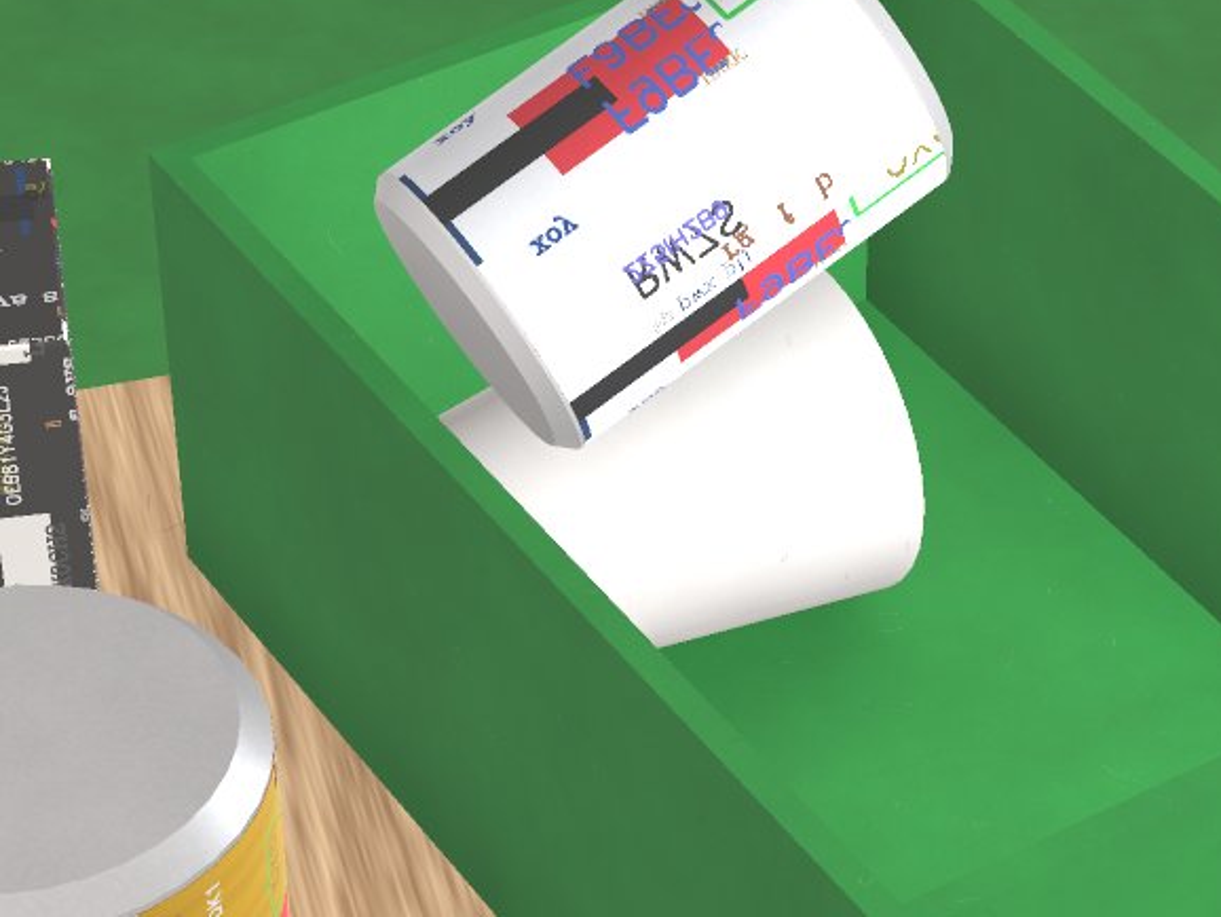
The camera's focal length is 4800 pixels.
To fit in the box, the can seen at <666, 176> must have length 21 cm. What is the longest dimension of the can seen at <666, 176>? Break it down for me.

Depth ≈ 104.6 cm
Endpoints: (450, 333), (887, 15)
Apparent size = sqrt((887 - 450)^2 + (333 - 15)^2) = 540 px
True size = depth * apparent size / focal length = 104.6 * 540 / 4800 = 11.8 cm
